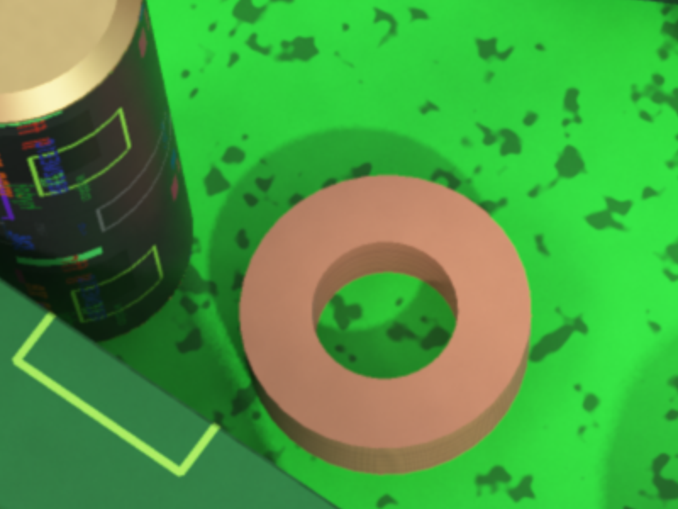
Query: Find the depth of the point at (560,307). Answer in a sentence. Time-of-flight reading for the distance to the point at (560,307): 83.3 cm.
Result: I'll go with the given 83.3 cm.
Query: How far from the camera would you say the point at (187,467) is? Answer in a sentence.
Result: The depth is 71.1 cm.
